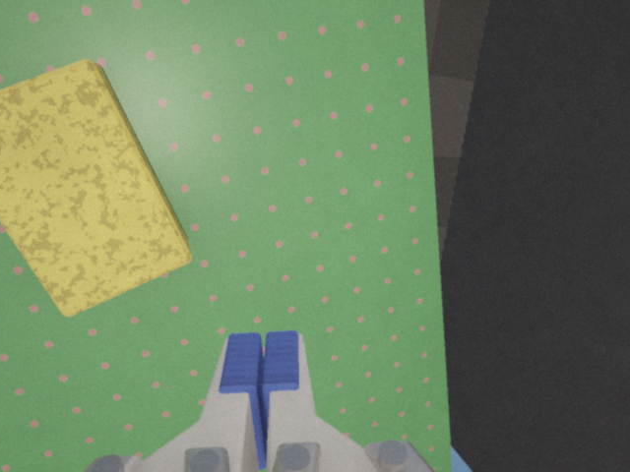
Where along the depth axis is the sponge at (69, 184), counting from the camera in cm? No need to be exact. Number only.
20
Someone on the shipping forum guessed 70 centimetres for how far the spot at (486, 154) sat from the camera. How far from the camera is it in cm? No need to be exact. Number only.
69
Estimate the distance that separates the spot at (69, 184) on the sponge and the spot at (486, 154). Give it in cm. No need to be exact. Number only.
63
